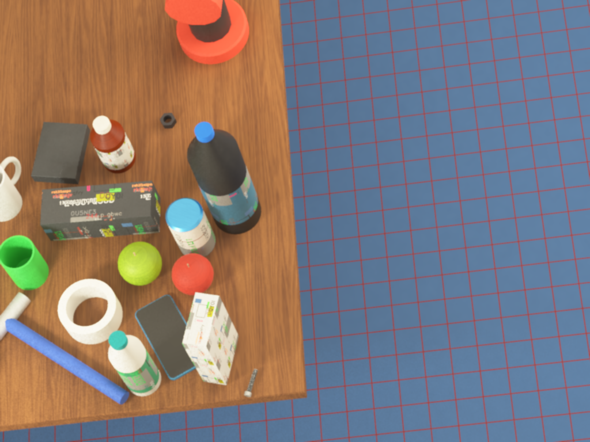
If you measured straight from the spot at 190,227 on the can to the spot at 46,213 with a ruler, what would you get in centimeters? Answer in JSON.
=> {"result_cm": 29}
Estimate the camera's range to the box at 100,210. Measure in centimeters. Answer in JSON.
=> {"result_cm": 302}
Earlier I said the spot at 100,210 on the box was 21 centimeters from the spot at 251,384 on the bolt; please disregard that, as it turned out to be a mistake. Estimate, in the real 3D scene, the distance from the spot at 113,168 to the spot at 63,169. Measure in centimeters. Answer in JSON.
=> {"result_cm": 9}
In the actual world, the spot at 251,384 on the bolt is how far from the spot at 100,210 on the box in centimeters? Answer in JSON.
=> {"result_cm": 42}
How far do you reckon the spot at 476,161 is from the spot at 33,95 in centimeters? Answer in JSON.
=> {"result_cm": 109}
